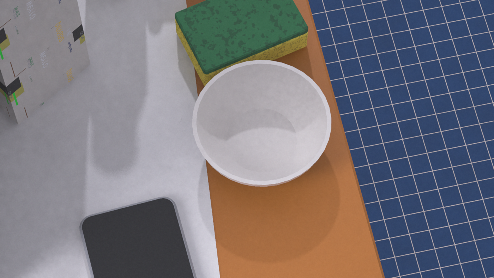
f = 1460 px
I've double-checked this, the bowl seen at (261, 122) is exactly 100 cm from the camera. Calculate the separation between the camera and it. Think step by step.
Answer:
Depth = 100.0 cm (as stated)
Answer: 100.0 cm
